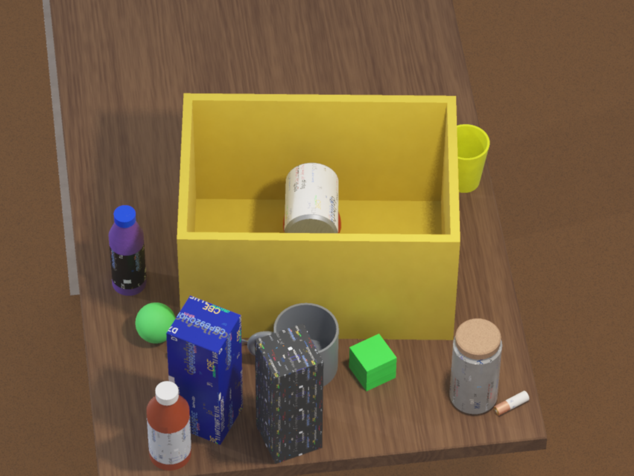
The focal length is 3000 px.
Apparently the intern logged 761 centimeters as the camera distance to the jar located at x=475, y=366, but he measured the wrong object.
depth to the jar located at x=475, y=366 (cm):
402
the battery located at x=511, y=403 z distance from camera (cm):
411
